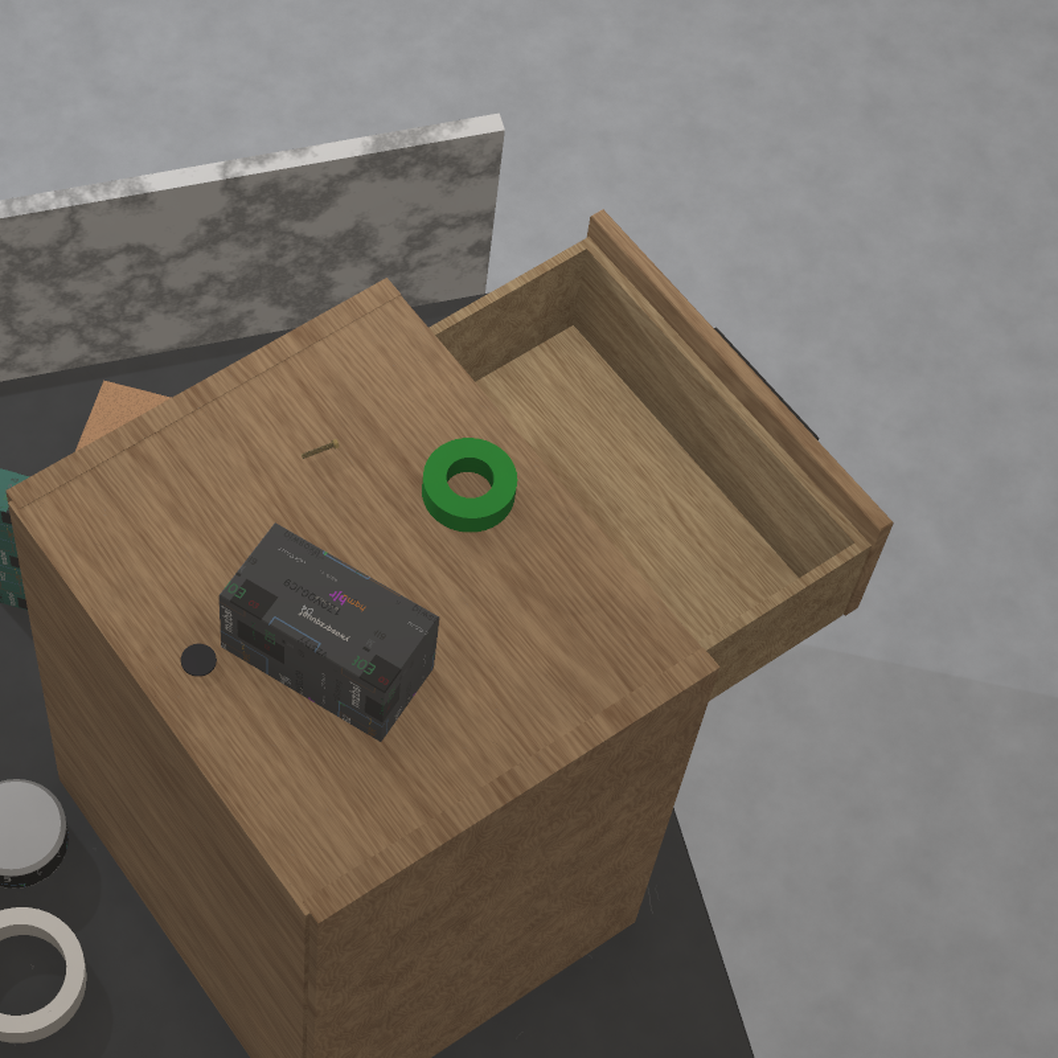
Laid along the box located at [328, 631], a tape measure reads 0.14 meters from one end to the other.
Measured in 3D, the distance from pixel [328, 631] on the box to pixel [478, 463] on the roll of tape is 0.2 meters.
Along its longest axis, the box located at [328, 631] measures 0.14 meters.
